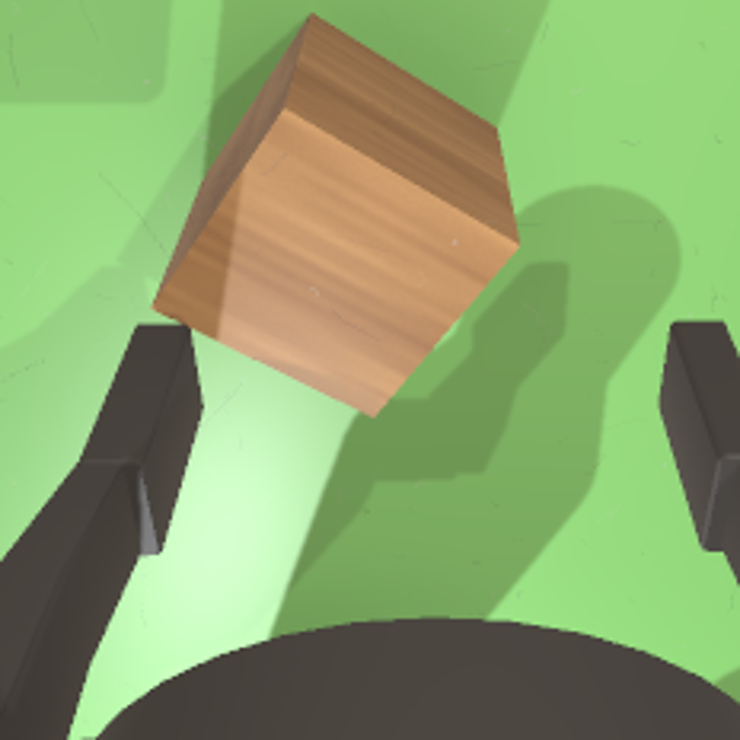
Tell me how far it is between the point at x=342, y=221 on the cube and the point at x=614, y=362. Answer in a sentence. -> That's roughly 0.11 metres.
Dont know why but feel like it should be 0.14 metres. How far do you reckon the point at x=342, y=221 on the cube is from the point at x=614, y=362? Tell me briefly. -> Roughly 0.11 metres in a straight line.
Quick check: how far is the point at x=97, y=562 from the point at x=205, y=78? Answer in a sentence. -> That's roughly 0.1 metres.
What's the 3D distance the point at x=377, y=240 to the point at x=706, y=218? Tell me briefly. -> ~0.09 metres
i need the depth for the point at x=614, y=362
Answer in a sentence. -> It's 0.24 metres away.
